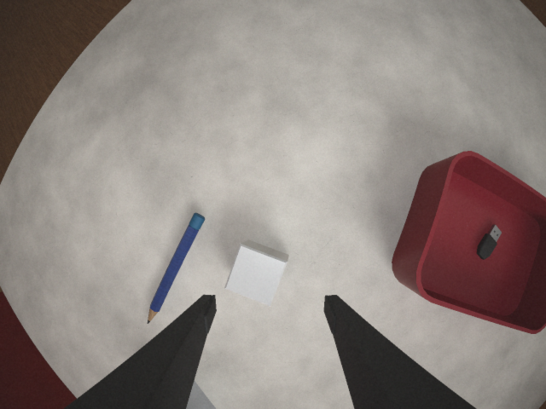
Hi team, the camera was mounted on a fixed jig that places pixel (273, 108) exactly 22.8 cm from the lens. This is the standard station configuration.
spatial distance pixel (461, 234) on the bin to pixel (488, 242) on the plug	2.9 cm
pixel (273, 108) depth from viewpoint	22.8 cm
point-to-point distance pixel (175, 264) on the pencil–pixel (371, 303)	16.8 cm
